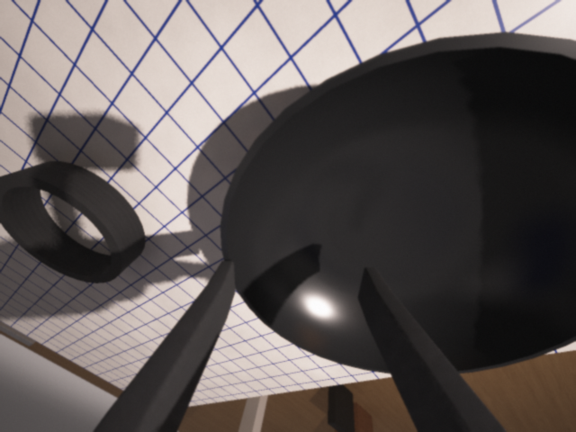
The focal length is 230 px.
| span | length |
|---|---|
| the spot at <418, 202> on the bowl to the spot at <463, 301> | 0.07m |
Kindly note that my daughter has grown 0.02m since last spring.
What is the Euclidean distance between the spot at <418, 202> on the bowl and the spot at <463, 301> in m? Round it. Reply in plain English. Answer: 0.07m
